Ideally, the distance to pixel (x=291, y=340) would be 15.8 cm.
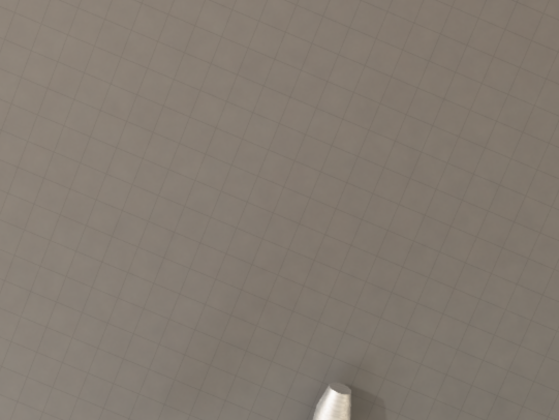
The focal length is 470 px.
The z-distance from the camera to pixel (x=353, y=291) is 13.8 cm.
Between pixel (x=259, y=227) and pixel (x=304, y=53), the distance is 5.1 cm.
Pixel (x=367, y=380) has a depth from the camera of 14 cm.
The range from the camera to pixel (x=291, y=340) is 14.1 cm.
